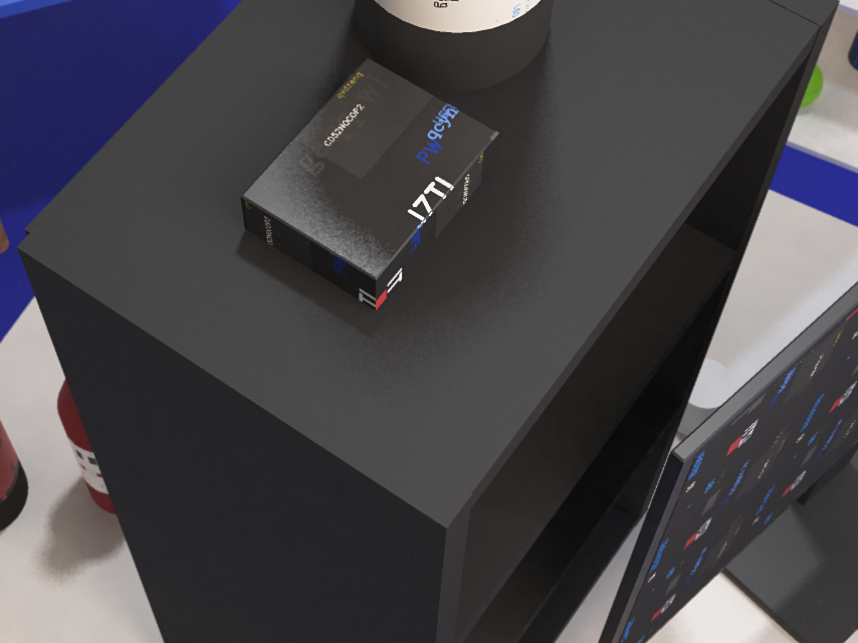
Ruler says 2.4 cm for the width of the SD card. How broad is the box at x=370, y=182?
~9.1 cm

